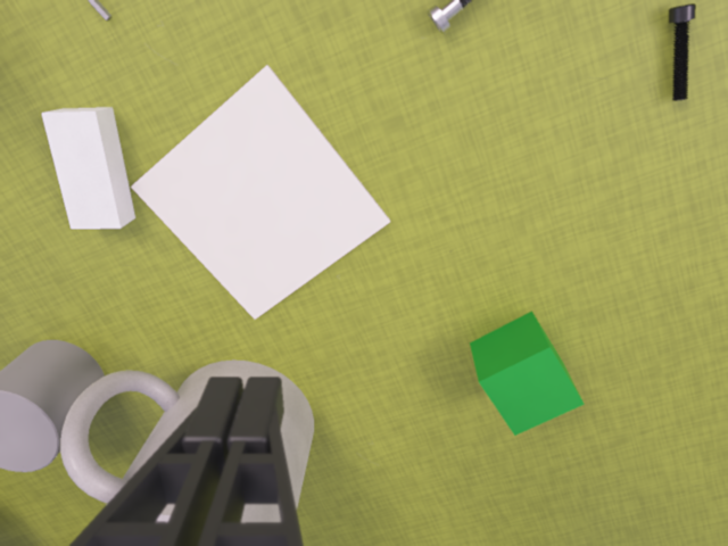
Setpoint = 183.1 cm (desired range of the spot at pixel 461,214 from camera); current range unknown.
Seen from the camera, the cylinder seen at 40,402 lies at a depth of 25.9 cm.
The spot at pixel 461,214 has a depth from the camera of 25.7 cm.
